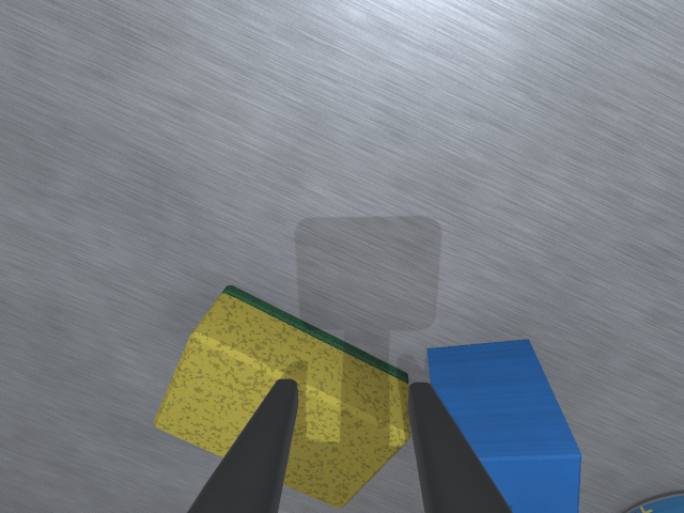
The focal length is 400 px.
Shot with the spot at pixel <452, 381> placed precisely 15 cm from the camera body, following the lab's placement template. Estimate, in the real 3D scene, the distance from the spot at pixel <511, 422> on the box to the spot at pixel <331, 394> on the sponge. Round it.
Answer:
6 cm
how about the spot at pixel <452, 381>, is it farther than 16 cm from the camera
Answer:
no
